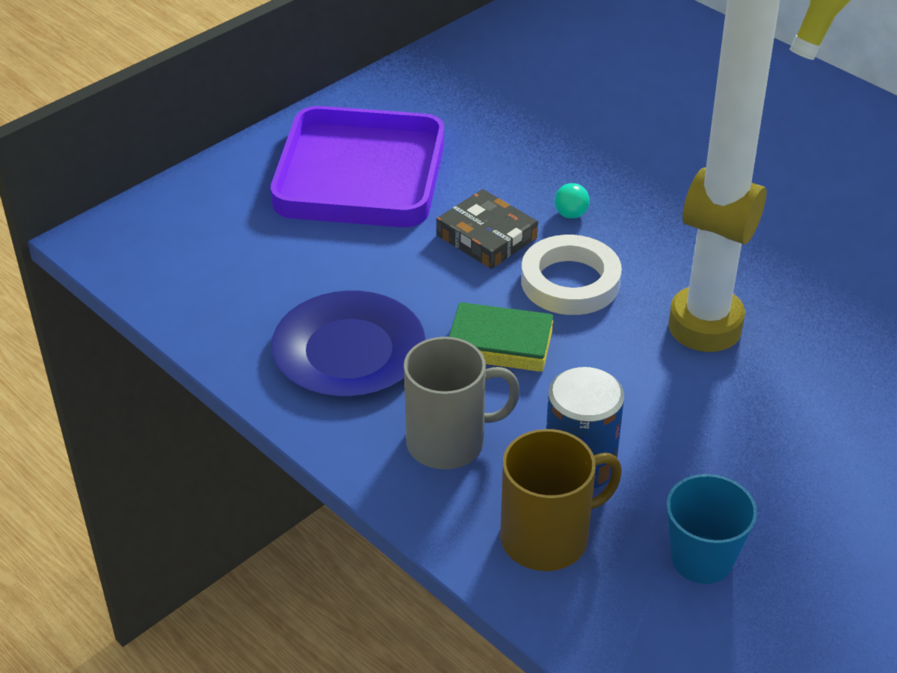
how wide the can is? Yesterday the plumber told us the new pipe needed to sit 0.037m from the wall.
0.07m, roughly.

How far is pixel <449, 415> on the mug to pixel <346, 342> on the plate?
approx 0.23m

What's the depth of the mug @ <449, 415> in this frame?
1.47m, roughly.

